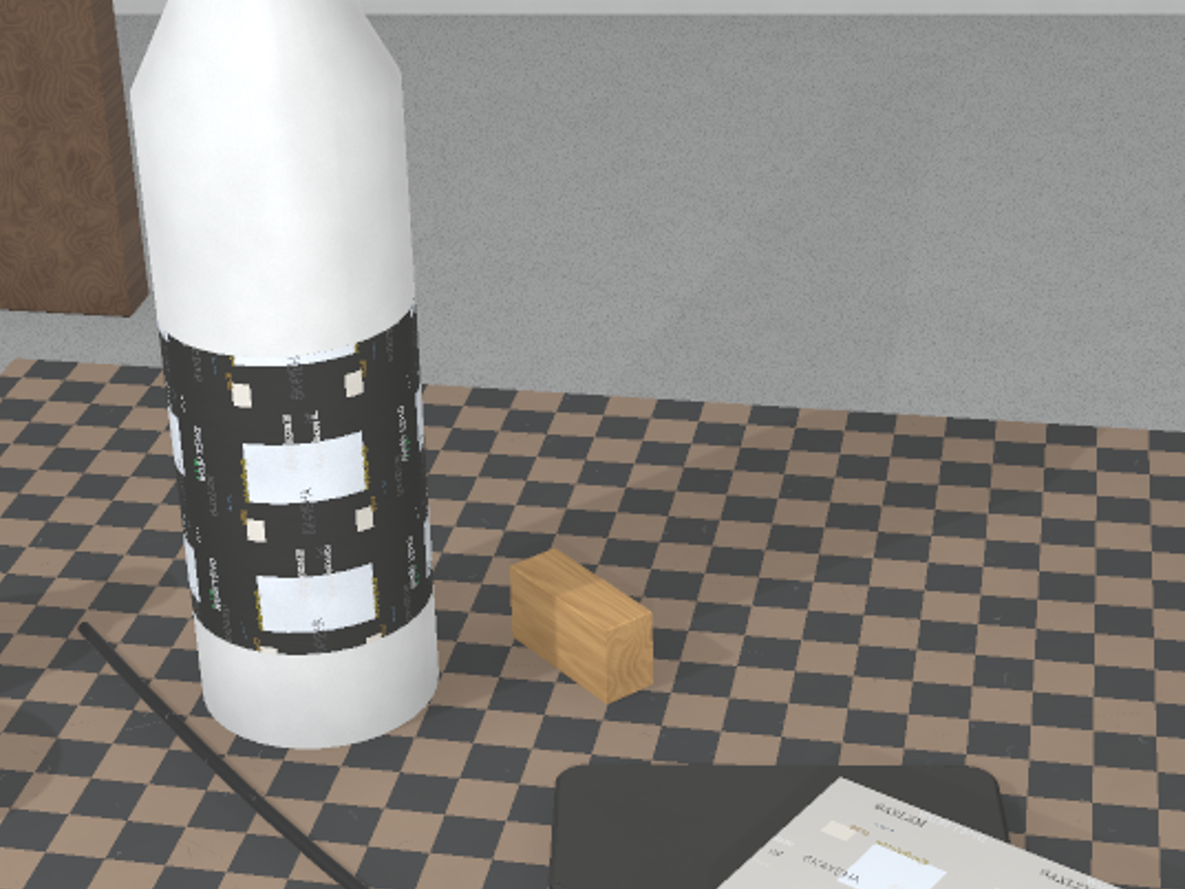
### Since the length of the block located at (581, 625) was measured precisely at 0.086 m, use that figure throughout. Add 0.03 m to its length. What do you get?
0.116 m.

